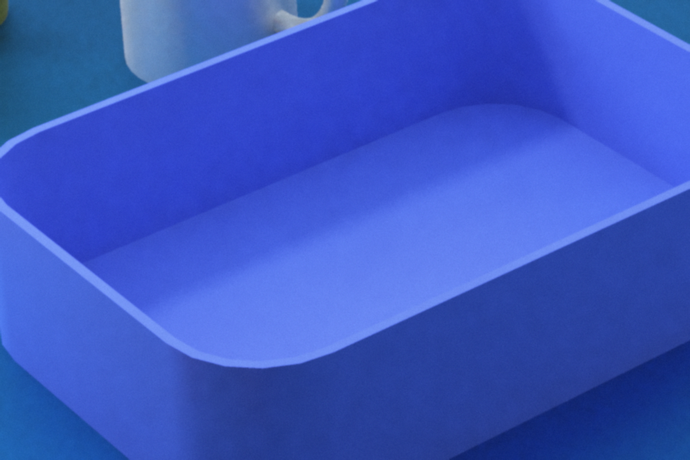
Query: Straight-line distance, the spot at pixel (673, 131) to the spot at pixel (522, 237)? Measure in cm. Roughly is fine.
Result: 8 centimetres
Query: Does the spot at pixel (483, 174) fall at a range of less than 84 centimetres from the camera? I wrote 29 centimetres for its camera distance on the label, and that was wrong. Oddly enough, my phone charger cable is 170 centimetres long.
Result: no
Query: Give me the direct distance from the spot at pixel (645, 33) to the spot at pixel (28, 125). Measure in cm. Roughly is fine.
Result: 27 centimetres
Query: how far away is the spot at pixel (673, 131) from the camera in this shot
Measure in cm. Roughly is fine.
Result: 116 centimetres
